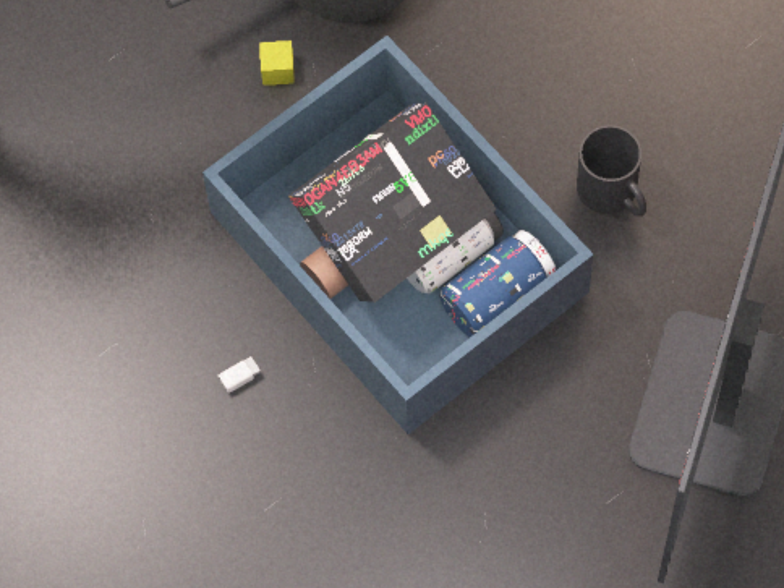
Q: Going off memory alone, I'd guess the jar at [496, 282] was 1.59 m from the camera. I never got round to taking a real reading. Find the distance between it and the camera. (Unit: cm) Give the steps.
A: Actual size ≈ 14.6 cm
Opposite edges: (450, 317), (542, 245)
Size in the image = sqrt((542 - 450)^2 + (317 - 245)^2) = 117 px
Focal length ≈ 2790 px
Depth = focal length * actual size / size in the image = 2790 * 14.6 / 117 = 348.2 cm
